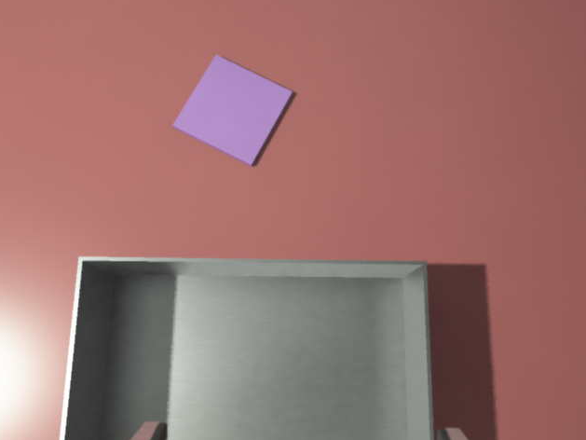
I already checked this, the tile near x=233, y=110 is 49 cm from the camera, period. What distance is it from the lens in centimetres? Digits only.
49
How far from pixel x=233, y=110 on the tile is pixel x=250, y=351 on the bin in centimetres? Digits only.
20.7
